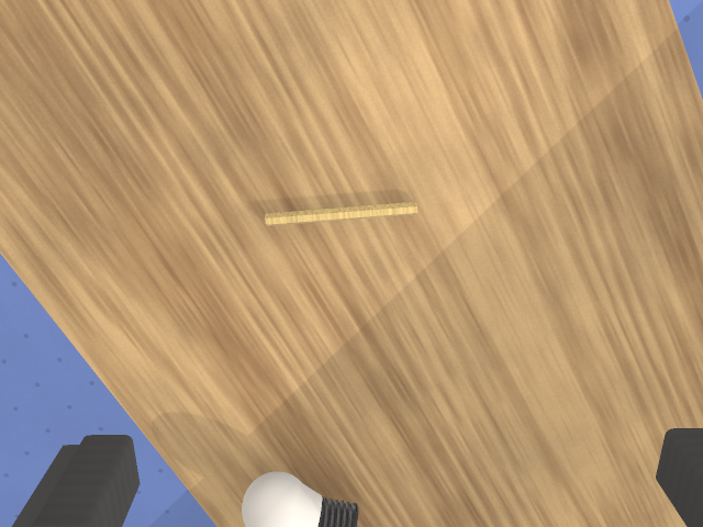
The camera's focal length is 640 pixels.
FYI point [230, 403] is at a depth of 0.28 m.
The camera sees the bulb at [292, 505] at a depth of 0.27 m.
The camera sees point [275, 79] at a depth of 0.23 m.
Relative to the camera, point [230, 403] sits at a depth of 0.28 m.
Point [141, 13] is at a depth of 0.22 m.
